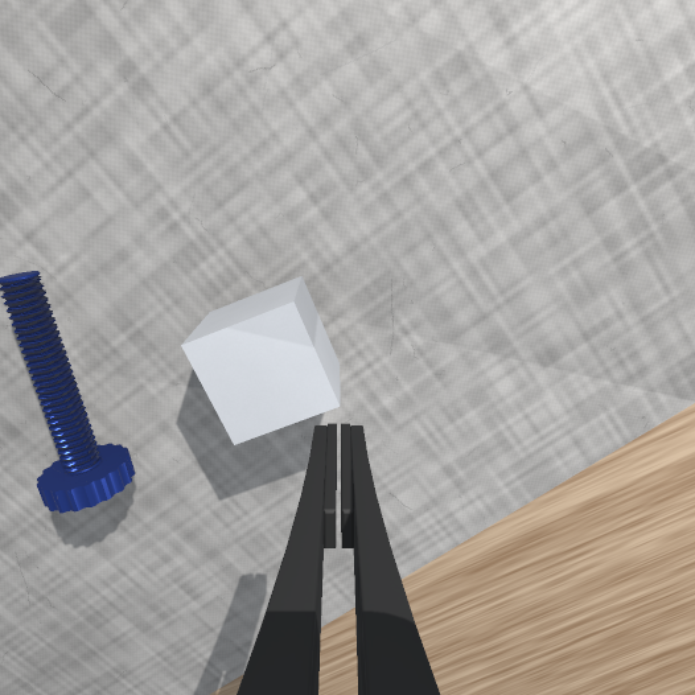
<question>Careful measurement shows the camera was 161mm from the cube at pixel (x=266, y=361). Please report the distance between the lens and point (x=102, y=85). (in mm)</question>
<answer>168</answer>
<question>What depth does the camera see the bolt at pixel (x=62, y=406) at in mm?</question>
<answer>183</answer>
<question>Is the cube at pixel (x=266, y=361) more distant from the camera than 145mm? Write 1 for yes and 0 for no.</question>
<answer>1</answer>
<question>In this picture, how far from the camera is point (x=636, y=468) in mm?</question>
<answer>221</answer>
